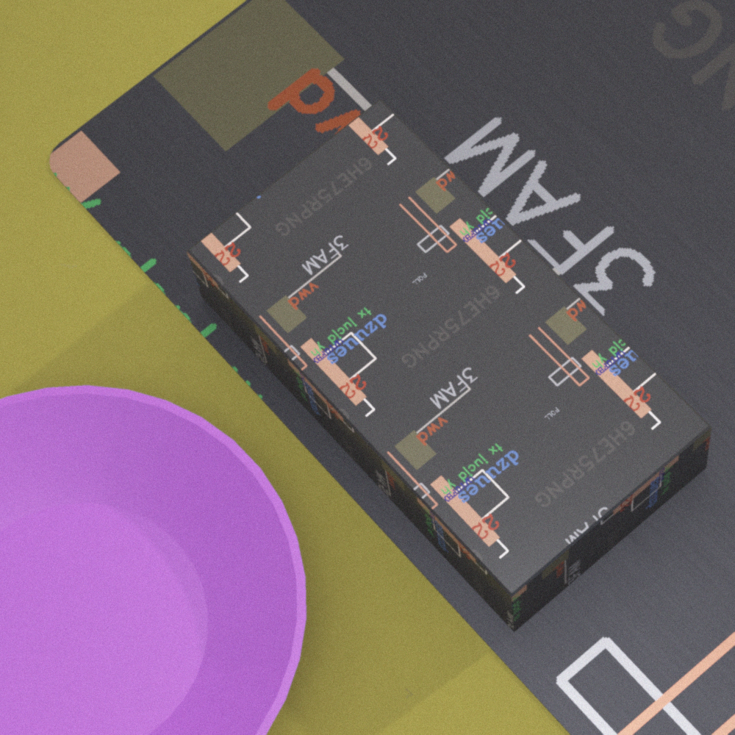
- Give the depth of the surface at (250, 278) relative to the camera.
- 84.6 cm
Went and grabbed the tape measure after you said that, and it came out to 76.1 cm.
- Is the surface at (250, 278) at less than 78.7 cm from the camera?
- yes
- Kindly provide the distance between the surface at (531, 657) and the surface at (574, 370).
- 8.6 cm
